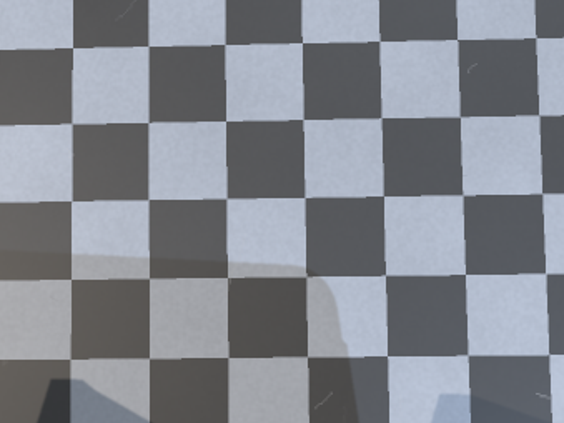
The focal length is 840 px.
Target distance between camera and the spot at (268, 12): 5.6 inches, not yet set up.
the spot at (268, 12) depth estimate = 4.9 inches
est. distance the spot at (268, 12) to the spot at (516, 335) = 2.4 inches
